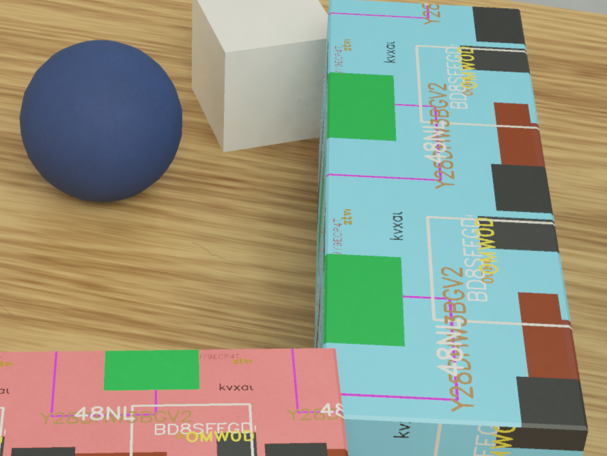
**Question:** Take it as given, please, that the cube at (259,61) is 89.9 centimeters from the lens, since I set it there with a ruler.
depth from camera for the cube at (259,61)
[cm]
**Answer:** The camera is 89.9 centimeters from the cube at (259,61).

